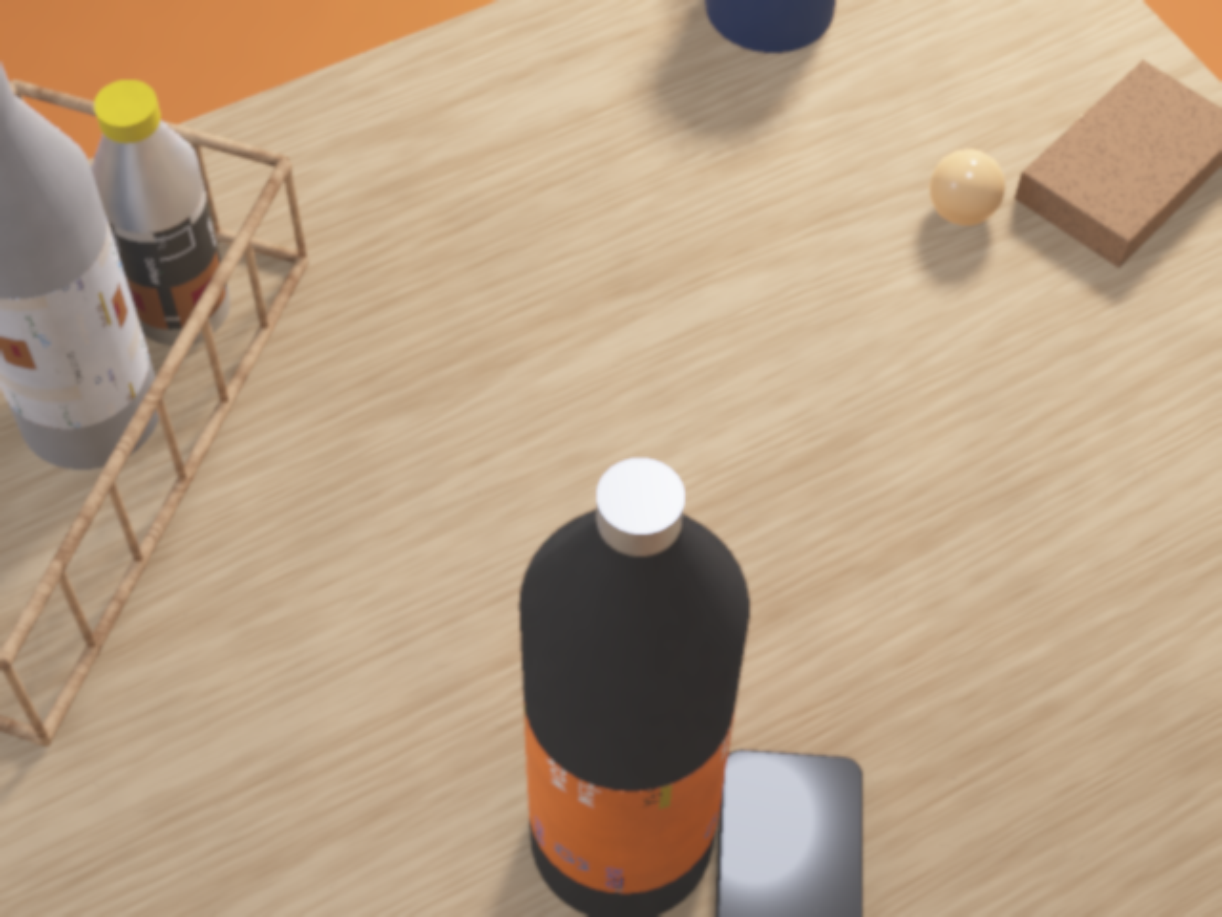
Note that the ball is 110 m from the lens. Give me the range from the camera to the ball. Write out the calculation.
110 m can't be right, so I'll go by the picture.
Real size ≈ 4.0 cm
Endpoints: (930, 188), (1003, 188)
Size in the image = 1003 − 930 = 73 px
Focal length ≈ 2000 px
Depth = focal length × real size / size in the image = 2000 × 4.0 / 73 = 109.6 cm
